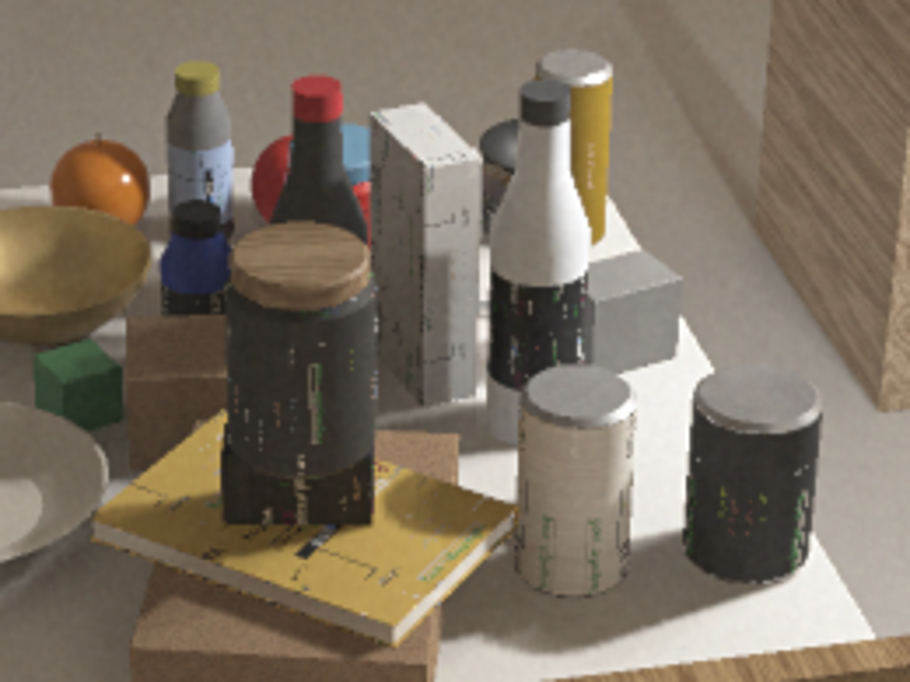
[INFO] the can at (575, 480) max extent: 0.4 feet
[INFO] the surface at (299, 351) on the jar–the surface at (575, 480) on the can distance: 0.6 feet
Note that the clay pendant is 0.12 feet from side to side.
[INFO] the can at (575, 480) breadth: 0.2 feet
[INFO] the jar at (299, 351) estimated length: 0.4 feet
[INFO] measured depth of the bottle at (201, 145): 6.6 feet
